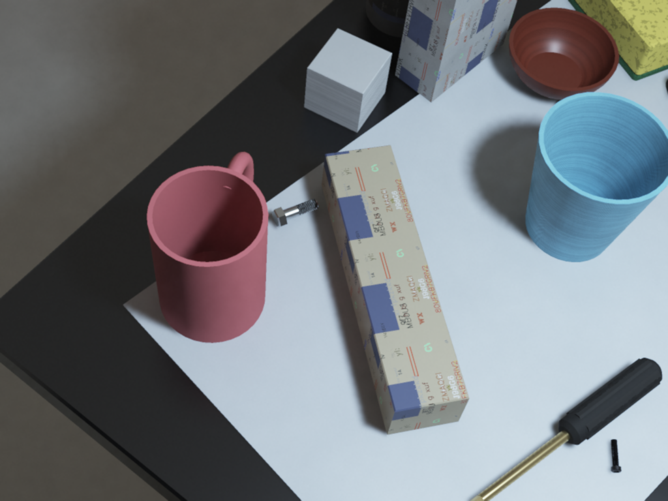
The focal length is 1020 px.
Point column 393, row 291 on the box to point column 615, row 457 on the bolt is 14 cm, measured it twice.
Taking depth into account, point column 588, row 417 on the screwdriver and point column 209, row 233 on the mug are 22 cm apart.
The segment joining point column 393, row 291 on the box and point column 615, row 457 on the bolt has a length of 14 cm.
